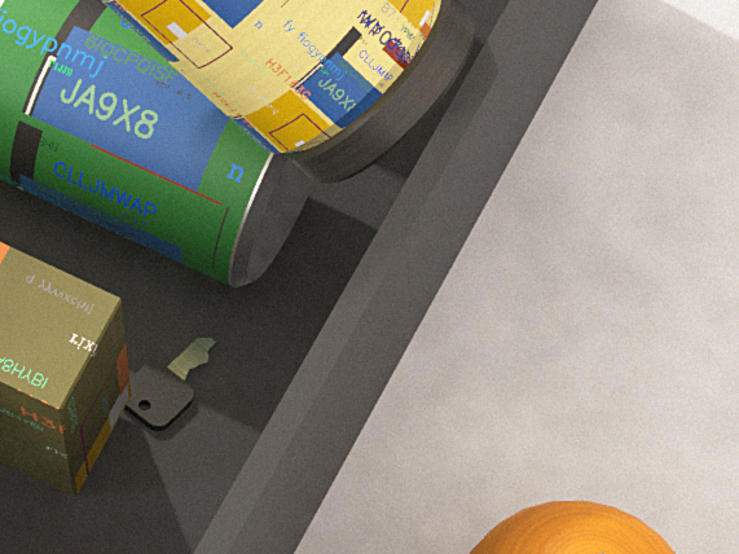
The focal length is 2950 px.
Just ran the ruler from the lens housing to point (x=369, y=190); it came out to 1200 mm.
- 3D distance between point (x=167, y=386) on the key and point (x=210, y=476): 41 mm
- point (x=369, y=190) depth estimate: 1200 mm
